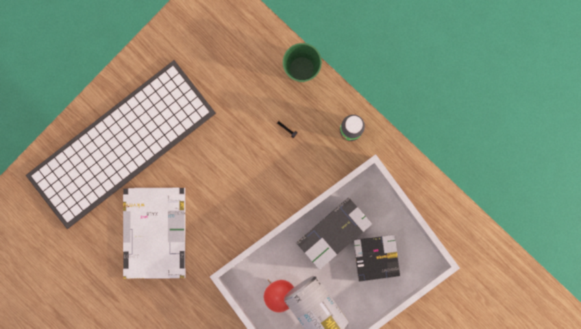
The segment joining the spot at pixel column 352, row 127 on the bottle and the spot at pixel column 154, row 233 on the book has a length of 0.43m.
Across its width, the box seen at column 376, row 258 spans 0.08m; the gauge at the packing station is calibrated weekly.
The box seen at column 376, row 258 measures 0.08m across.
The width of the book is 0.12m.
